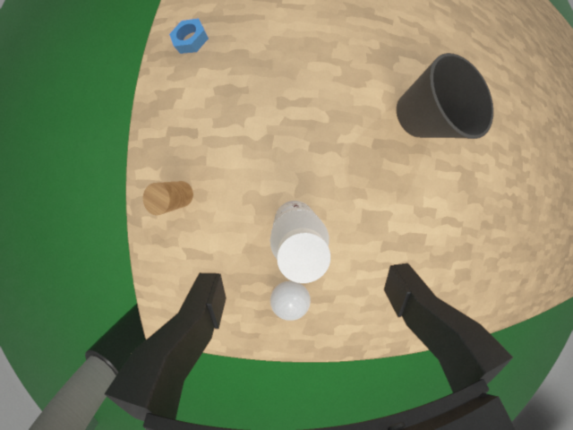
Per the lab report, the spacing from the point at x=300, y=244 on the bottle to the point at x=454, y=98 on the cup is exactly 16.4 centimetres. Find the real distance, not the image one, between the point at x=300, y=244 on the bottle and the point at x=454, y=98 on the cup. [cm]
A string stretched from the point at x=300, y=244 on the bottle to the point at x=454, y=98 on the cup would measure 16.4 centimetres.
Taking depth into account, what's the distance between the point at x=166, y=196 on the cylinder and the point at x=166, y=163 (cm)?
Measured point to point, the point at x=166, y=196 on the cylinder and the point at x=166, y=163 are 5.2 centimetres apart.
